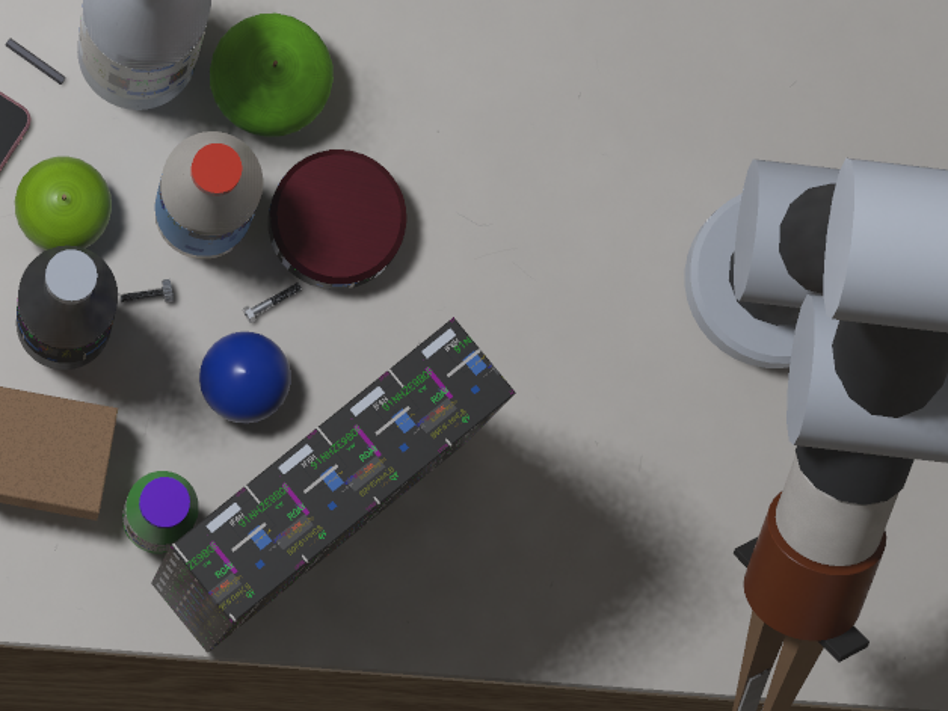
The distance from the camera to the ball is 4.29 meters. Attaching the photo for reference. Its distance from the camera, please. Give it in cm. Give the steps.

Depth ≈ 429.0 cm (from the question)
No estimate is needed, so the answer is 429.0 cm.
